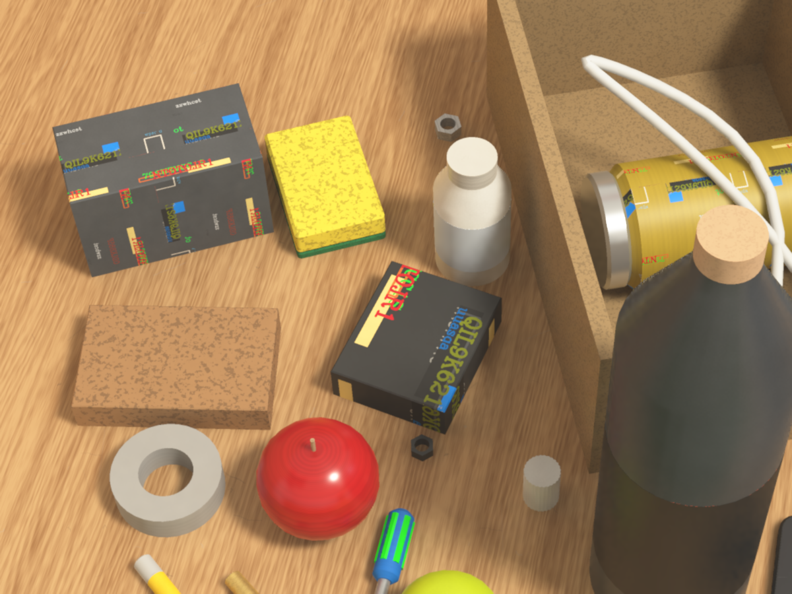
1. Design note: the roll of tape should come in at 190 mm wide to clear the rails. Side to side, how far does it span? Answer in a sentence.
It measures about 64 mm.
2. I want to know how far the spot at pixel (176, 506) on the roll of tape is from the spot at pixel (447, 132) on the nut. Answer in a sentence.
It comes to 325 mm.
